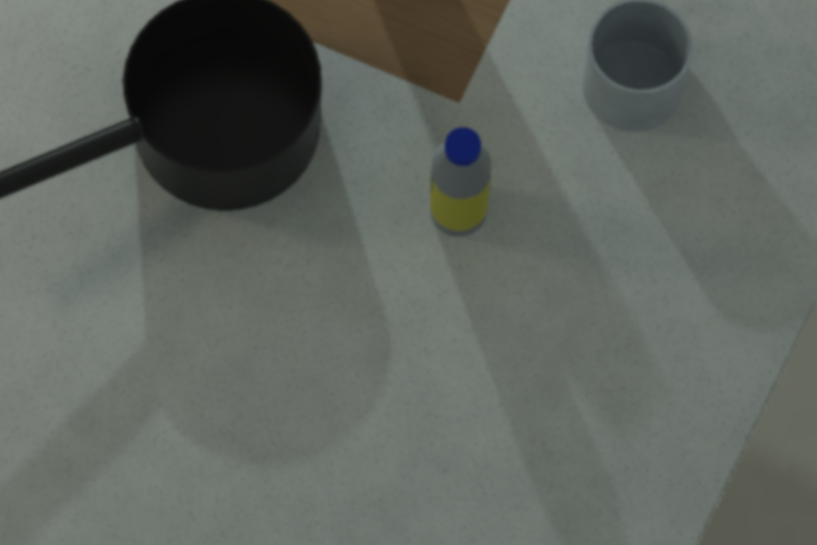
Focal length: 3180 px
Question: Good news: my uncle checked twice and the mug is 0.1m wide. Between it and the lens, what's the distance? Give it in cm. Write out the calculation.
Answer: Physical size = 10.0 cm, as given
Opposite edges: (590, 109), (682, 17)
Apparent size = √((682 − 590)² + (109 − 17)²) = 130 px
Distance = focal length × physical size ÷ apparent size = 3180 × 10.0 ÷ 130 = 244.6 cm
